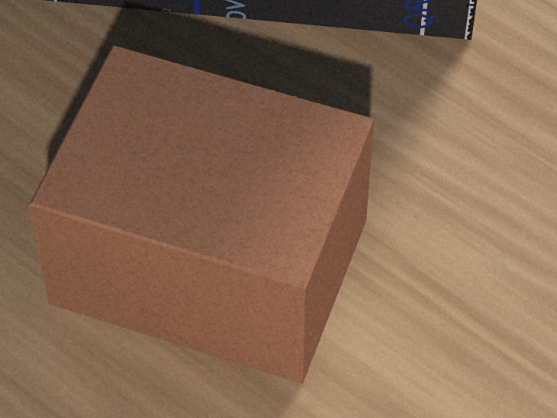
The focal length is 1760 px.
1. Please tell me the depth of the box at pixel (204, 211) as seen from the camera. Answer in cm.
Approximately 51.9 cm.
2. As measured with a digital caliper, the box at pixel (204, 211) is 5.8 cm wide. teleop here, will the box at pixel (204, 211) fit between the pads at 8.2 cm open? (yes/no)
Yes.
